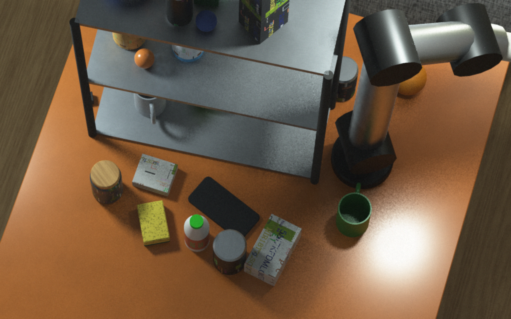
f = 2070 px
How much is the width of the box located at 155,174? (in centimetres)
9
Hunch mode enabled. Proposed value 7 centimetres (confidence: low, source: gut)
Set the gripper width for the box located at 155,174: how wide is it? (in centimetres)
9
